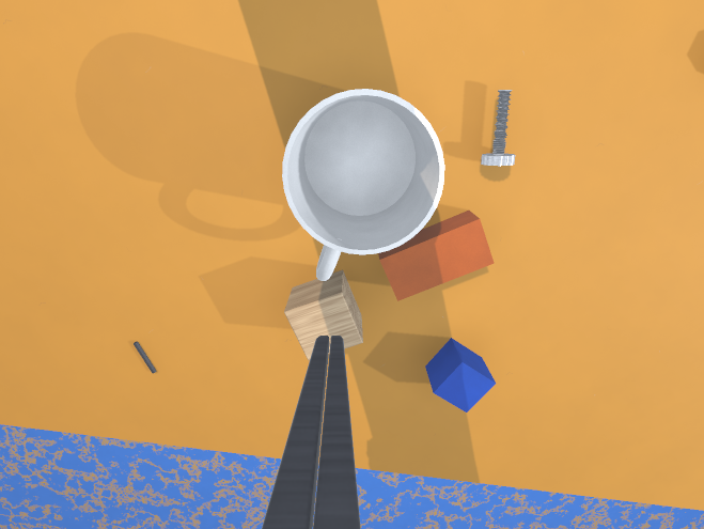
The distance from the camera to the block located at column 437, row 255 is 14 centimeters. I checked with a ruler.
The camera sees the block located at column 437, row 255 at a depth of 14 centimeters.
